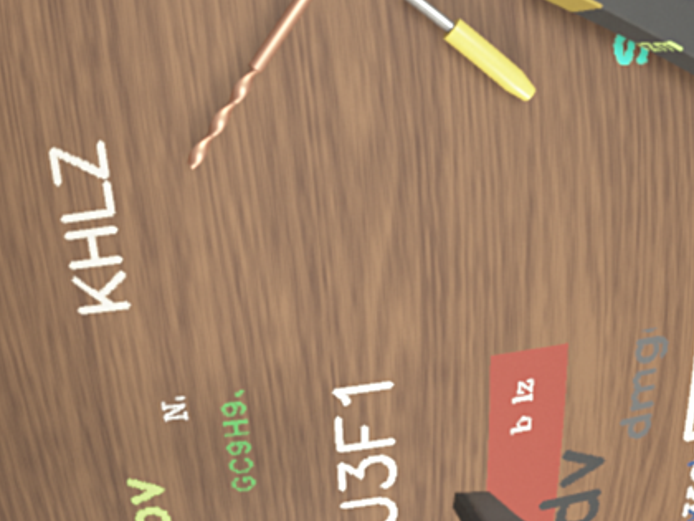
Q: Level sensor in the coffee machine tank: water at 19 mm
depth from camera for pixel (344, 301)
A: ~234 mm.
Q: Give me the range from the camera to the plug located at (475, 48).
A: ~213 mm.
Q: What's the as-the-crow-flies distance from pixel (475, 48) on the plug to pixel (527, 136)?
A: ~36 mm.
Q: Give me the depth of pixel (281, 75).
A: ~213 mm.
